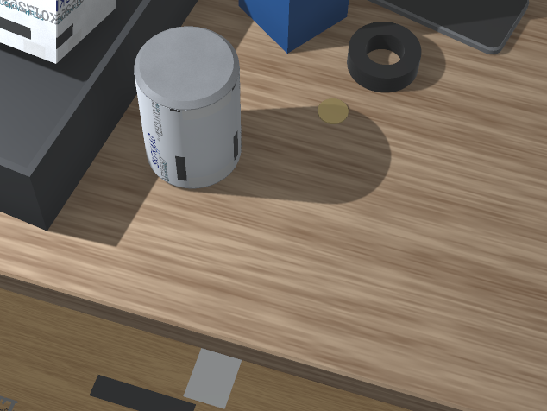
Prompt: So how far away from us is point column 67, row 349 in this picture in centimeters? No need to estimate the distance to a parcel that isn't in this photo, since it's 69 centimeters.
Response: 150 centimeters

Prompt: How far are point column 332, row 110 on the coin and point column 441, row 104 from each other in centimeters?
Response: 9 centimeters

